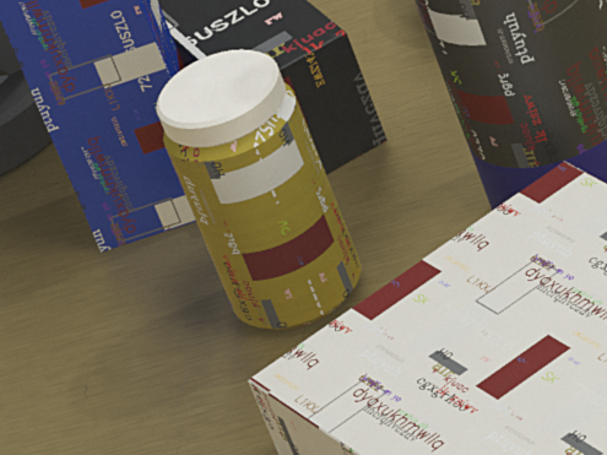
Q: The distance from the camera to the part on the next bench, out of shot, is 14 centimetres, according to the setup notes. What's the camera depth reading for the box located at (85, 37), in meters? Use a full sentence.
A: Measured from the camera, the box located at (85, 37) is 2.05 m away.
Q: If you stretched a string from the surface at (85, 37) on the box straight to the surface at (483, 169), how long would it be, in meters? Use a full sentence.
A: The vector from the surface at (85, 37) on the box to the surface at (483, 169) has a length of 0.21 m.
